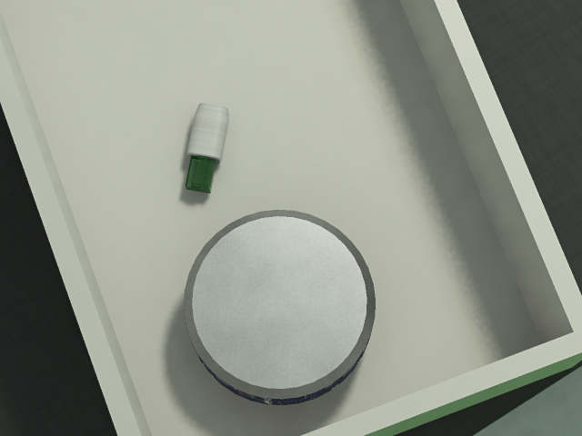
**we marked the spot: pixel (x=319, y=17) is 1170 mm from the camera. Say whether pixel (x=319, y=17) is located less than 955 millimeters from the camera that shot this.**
No

